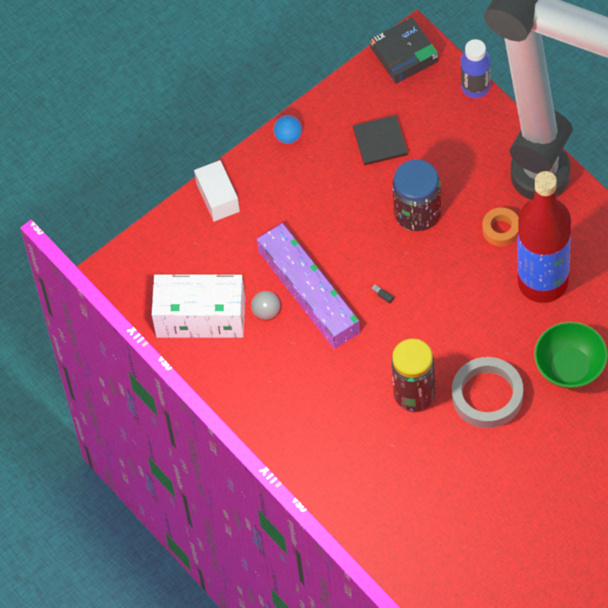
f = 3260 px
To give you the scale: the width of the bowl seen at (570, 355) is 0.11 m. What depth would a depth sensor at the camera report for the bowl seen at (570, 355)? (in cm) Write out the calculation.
Actual size = 11.0 cm (given)
Edges: (538, 339), (602, 370)
Size in pixels = sqrt((602 - 538)**2 + (370 - 339)**2) = 71 px
Depth = focal length * actual size / size in pixels = 3260 * 11.0 / 71 = 505.1 cm
